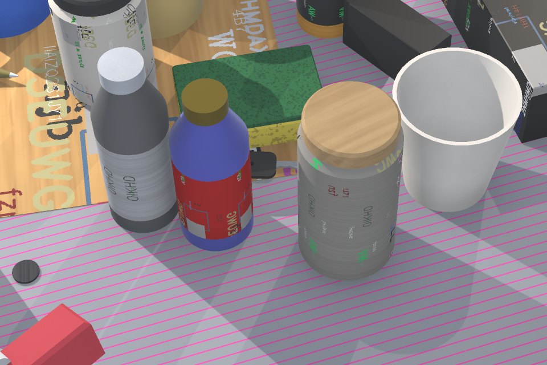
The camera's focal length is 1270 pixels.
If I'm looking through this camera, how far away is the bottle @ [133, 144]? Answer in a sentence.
The scene depth at the bottle @ [133, 144] is 84.5 centimetres.
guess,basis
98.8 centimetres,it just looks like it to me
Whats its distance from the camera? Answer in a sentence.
Relative to the camera, the bottle @ [133, 144] sits at a depth of 84.5 centimetres.
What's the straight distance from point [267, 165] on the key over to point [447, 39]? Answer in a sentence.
The Euclidean distance from point [267, 165] on the key to point [447, 39] measures 16.8 centimetres.
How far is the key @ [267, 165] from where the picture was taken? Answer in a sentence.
The scene depth at the key @ [267, 165] is 95.9 centimetres.
